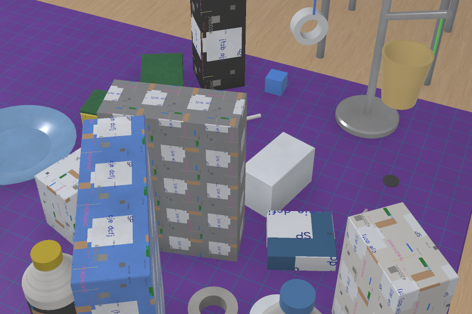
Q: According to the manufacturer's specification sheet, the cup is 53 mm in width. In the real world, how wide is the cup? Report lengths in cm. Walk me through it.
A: Physical size ≈ 5.3 cm (given)
So the width is 5.3 cm.
